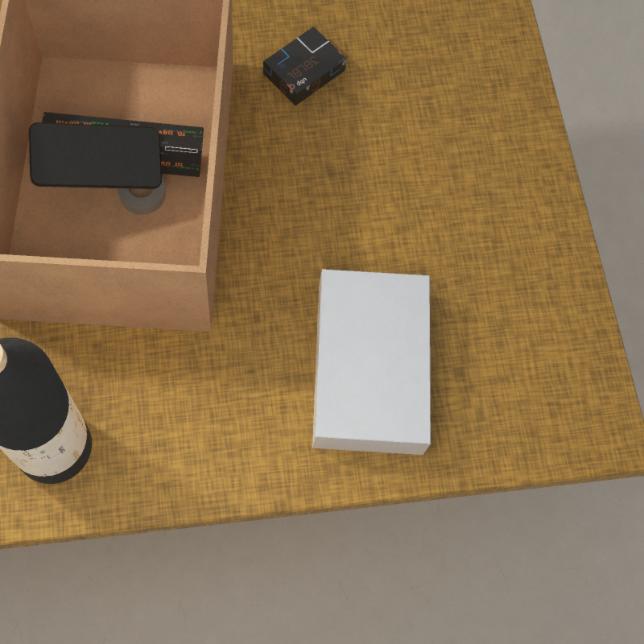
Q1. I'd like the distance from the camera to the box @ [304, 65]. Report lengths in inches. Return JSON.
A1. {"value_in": 49.6}

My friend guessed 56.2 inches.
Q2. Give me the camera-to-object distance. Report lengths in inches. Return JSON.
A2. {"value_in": 49.6}

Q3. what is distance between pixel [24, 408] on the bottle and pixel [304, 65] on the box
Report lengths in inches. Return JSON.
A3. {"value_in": 24.8}

